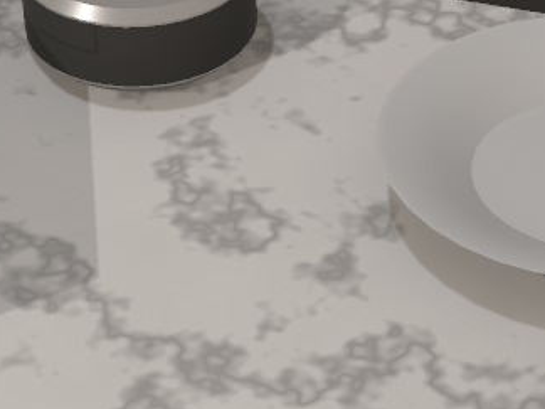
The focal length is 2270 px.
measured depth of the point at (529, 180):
758 mm.
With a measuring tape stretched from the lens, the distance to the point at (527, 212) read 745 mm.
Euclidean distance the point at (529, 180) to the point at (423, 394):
107 mm.
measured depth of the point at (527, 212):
745 mm.
